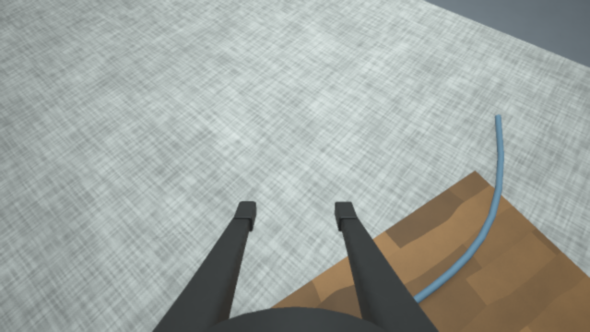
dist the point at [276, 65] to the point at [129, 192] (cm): 20.9
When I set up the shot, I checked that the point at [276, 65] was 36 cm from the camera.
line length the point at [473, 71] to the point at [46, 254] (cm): 47.1
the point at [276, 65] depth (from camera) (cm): 36
